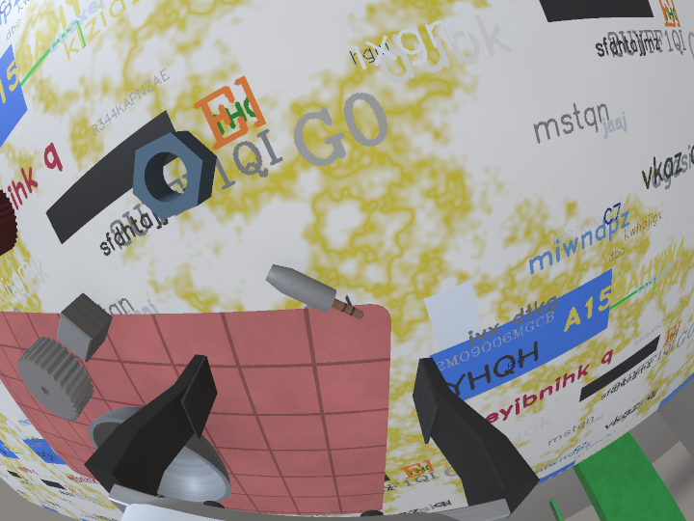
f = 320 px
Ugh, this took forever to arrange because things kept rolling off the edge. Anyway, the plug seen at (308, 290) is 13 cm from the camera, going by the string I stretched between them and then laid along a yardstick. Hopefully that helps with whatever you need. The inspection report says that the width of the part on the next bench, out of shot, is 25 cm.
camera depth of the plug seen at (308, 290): 13 cm
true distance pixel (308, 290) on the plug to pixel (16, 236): 19 cm
